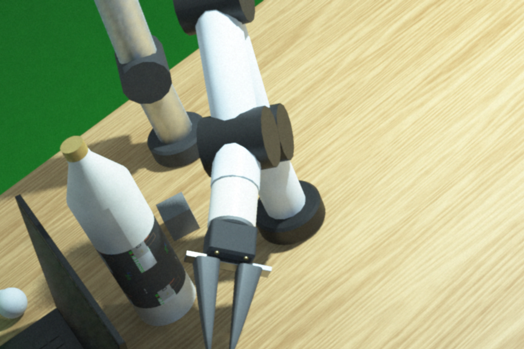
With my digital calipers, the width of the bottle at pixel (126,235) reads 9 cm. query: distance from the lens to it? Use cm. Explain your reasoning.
Real size ≈ 9.0 cm (from the question)
Edges: (94, 247), (151, 211)
Size in pixels = √((151 − 94)² + (247 − 211)²) = 67 px
Focal length ≈ 1100 px
Depth = focal length × real size / size in pixels = 1100 × 9.0 / 67 = 147.8 cm
